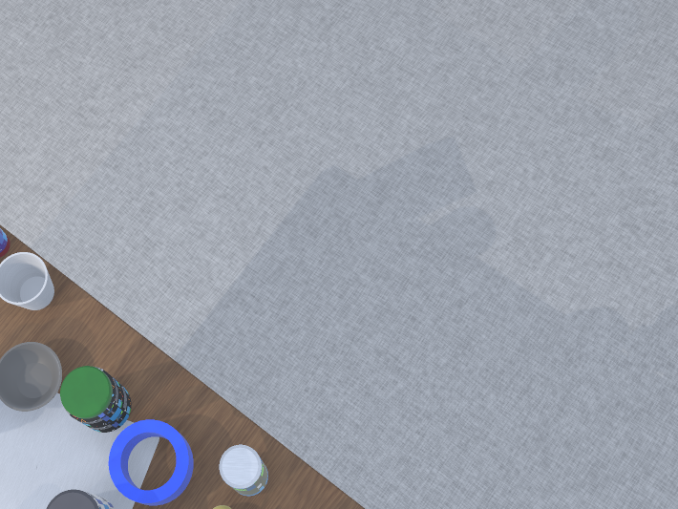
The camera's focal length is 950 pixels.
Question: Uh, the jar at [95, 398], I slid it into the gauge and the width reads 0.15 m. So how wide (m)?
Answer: 0.15 m

